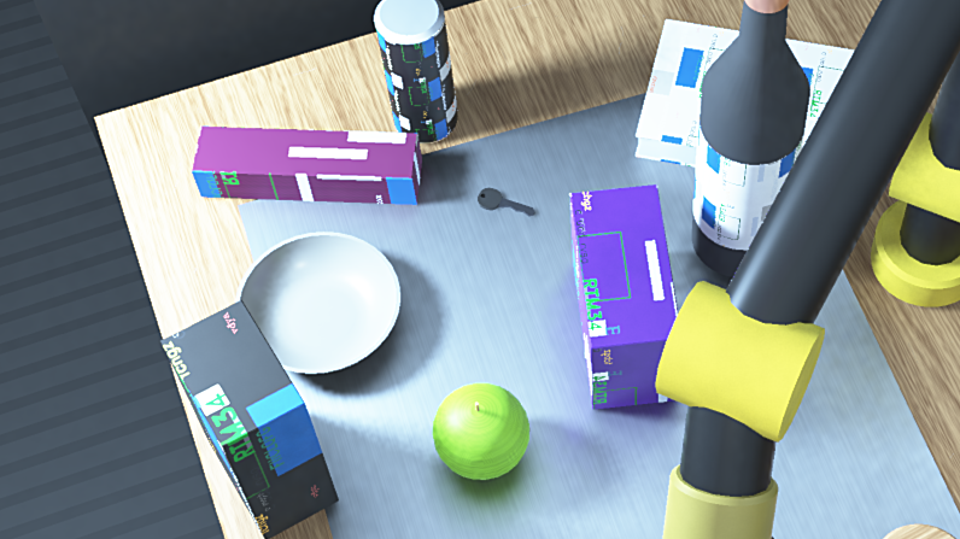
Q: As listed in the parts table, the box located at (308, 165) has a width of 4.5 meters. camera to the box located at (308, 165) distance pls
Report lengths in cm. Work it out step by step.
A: 4.5 meters can't be right, so I'll go by the picture.
Actual size ≈ 5.5 cm
Edges: (305, 200), (308, 131)
Size in the image = √((308 - 305)² + (200 - 131)²) = 69 px
Focal length ≈ 1700 px
Depth = focal length · actual size / size in the image = 1700 · 5.5 / 69 = 135.5 cm
